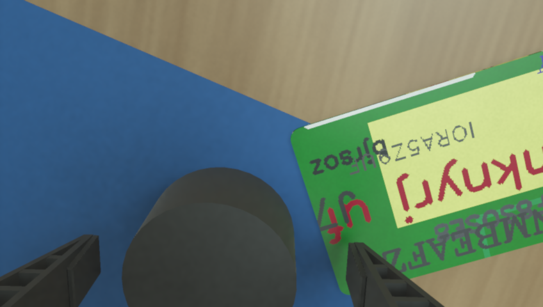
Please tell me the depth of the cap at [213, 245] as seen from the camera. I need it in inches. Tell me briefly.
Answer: Along the camera's viewing axis, the cap at [213, 245] is 4.7 in out.
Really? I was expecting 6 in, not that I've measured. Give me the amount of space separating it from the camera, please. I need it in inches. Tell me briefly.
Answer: The range from the camera to the cap at [213, 245] is 4.7 in.
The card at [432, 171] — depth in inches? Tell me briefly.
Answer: Relative to the camera, the card at [432, 171] sits at a depth of 5.5 in.
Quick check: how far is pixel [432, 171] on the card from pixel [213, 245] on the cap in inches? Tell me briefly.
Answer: The distance from pixel [432, 171] on the card to pixel [213, 245] on the cap is 2.5 in.
